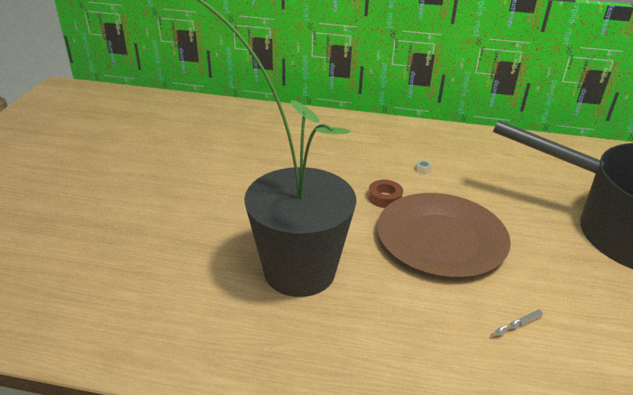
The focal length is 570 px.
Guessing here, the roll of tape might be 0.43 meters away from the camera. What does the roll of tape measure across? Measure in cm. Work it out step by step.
Distance from the camera: about 97.0 cm
Edges: (368, 194), (402, 194)
Size in the image = 402 - 368 = 34 px
Actual size = distance from the camera * size in the image / focal length = 97.0 * 34 / 570 = 5.8 cm
